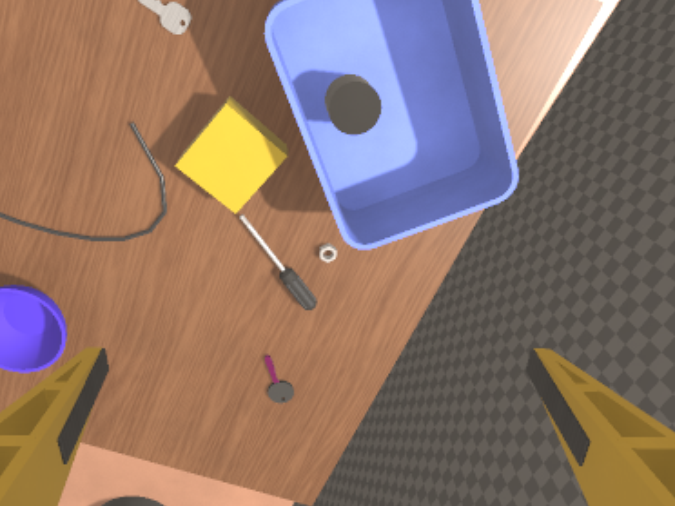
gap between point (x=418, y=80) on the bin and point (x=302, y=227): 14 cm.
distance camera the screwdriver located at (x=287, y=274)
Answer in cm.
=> About 45.8 cm
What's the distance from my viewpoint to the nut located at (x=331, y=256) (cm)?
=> About 46.5 cm
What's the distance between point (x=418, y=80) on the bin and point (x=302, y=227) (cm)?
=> 14 cm
